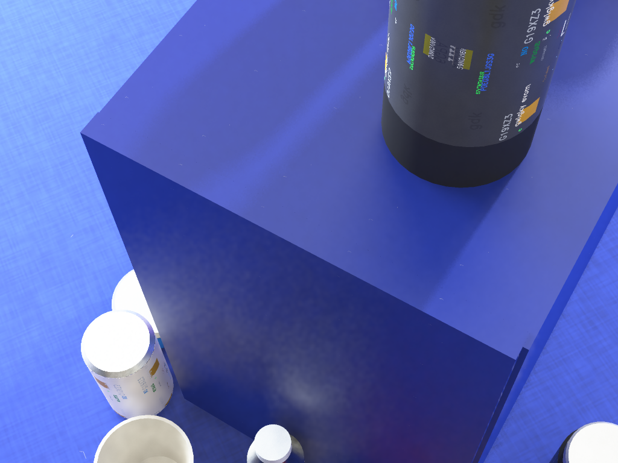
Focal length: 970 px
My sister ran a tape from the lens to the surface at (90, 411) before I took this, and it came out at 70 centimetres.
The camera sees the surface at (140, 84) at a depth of 42.7 centimetres.
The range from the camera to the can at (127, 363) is 62.2 centimetres.
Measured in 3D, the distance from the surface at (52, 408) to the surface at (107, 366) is 10.7 centimetres.
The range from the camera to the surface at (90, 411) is 70 centimetres.
